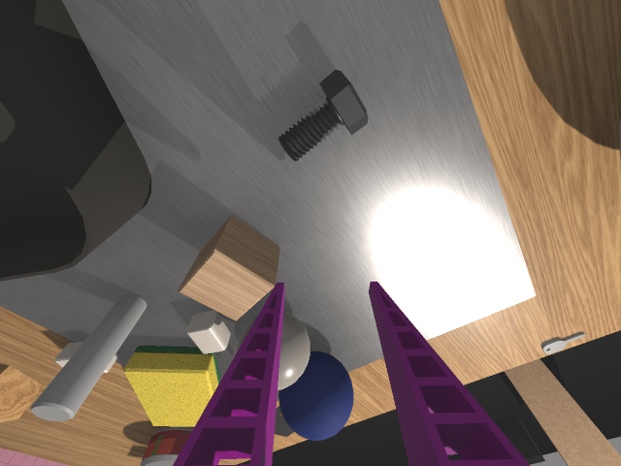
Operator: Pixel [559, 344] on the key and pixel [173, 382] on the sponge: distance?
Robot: roughly 376 mm
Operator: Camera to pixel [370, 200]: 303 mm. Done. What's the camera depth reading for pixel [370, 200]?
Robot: 303 mm
